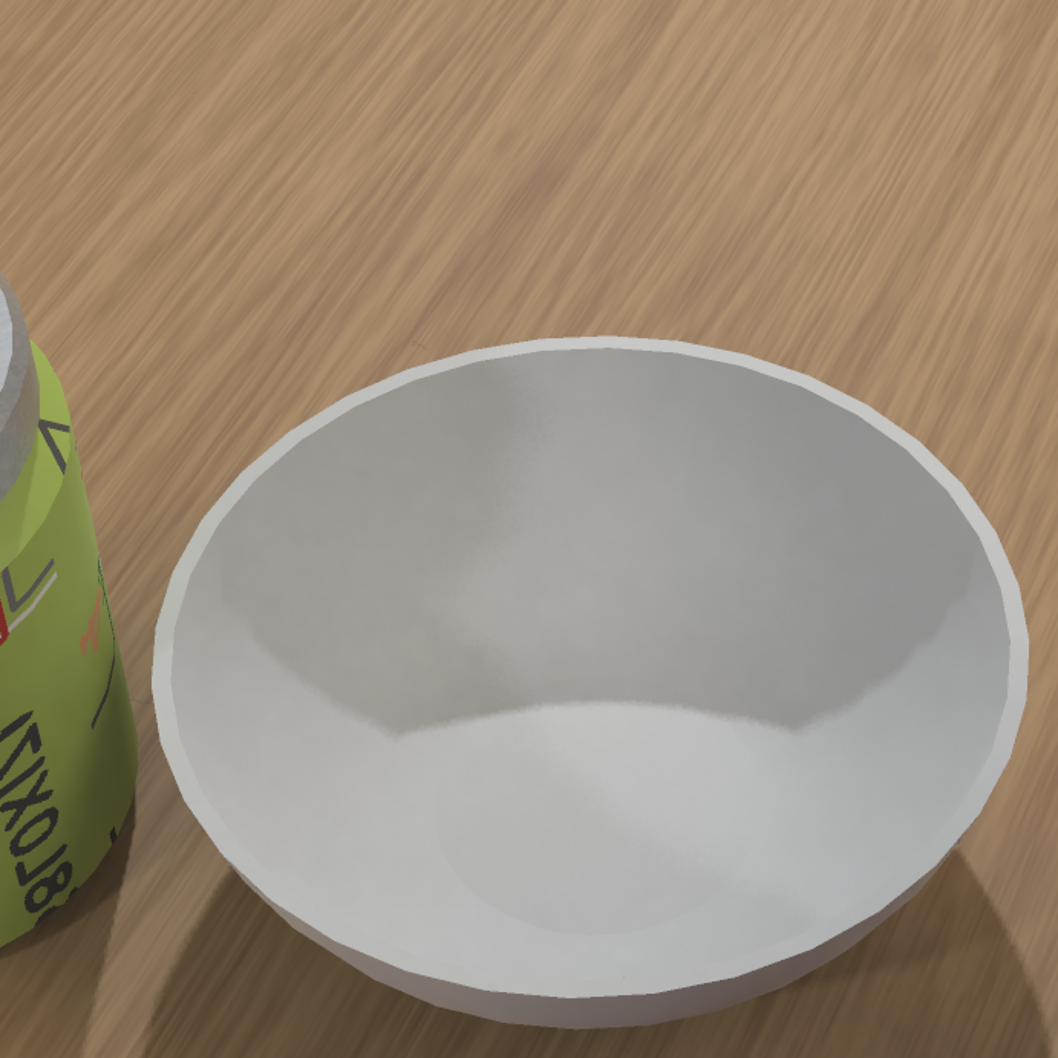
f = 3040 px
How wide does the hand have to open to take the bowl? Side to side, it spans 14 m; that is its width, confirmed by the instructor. I think there's been a mix-up: it looks like 13.7 centimetres, not 14 m.
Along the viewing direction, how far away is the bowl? 53.1 centimetres.
